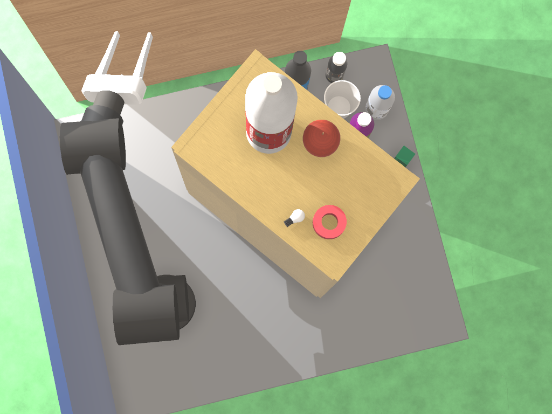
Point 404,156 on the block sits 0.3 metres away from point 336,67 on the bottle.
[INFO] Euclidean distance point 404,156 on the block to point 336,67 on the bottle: 0.3 metres
